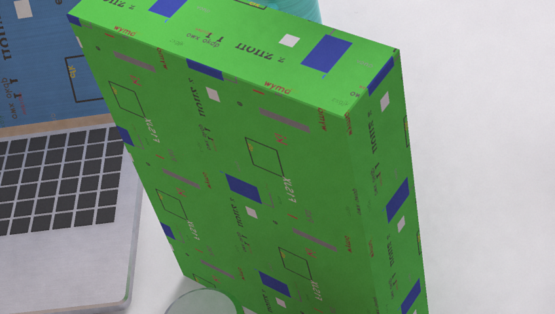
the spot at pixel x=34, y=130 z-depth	0.88 m
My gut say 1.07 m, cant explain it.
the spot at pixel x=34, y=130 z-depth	0.88 m
